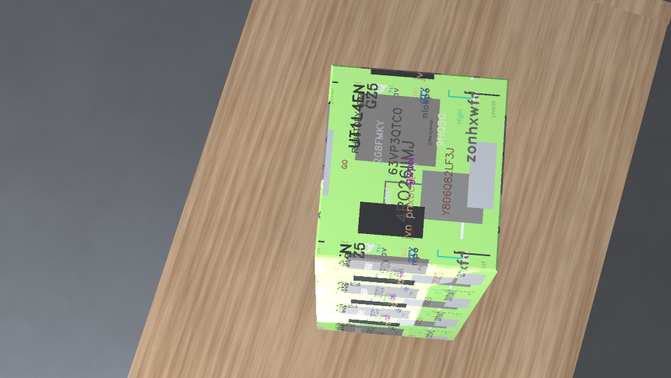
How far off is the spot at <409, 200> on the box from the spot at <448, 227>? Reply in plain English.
Straight-line distance, the spot at <409, 200> on the box to the spot at <448, 227>: 1.7 centimeters.

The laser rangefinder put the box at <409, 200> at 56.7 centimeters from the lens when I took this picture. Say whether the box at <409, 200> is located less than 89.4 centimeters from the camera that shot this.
yes

